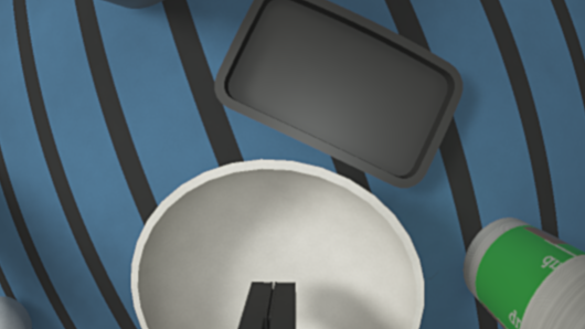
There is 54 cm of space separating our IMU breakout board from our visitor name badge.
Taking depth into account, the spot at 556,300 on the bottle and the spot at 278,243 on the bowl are 11.7 cm apart.
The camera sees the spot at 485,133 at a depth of 14.5 cm.
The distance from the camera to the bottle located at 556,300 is 8.4 cm.
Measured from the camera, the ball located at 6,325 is 14.2 cm away.
